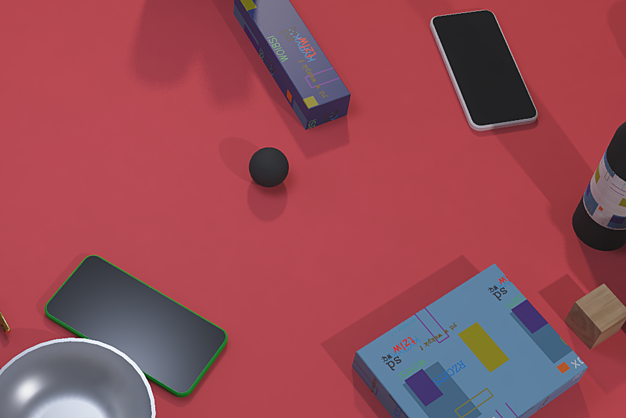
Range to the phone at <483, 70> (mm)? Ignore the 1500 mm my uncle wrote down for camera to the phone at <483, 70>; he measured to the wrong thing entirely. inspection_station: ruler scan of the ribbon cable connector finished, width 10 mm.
1269

